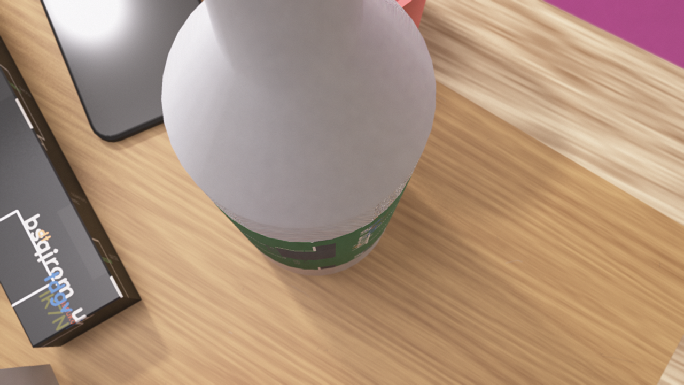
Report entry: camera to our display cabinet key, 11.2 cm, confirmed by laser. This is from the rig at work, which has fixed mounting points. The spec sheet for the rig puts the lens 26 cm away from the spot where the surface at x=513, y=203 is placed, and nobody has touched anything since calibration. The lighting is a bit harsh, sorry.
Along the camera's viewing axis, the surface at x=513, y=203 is 26 cm out.
